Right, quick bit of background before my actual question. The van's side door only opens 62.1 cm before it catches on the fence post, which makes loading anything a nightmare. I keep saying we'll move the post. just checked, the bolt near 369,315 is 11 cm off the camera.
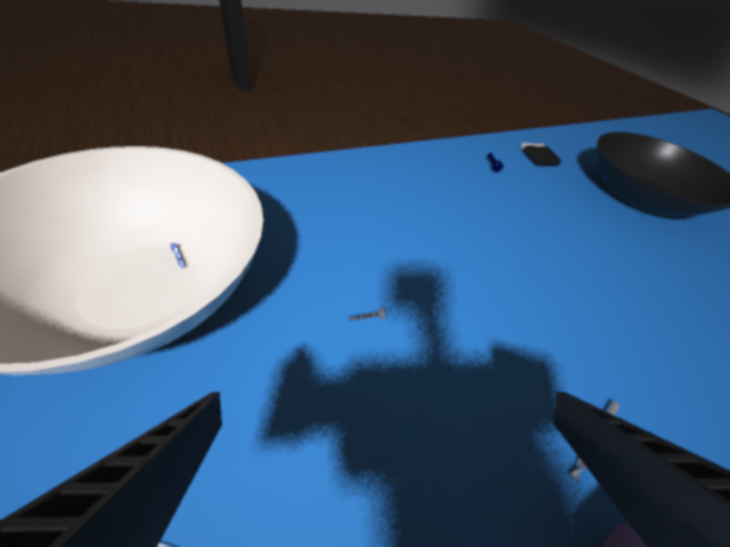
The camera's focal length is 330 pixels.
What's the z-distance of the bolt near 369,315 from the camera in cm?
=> 11 cm.
